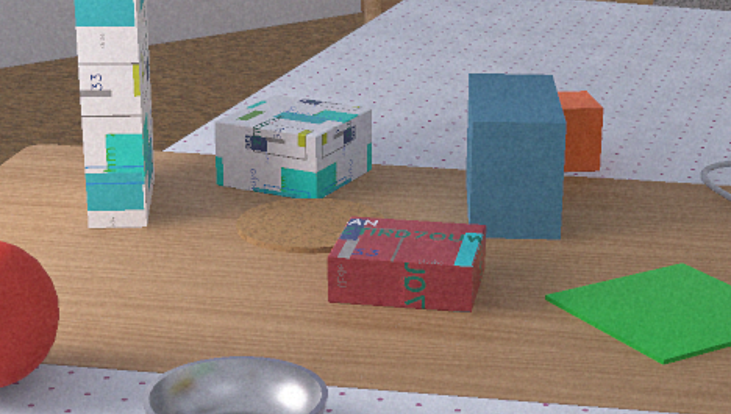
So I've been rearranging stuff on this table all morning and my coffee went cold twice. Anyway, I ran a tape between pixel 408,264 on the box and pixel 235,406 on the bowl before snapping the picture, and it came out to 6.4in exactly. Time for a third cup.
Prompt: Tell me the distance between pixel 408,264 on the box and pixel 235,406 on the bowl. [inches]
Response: 6.4

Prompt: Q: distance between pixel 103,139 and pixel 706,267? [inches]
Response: 15.2

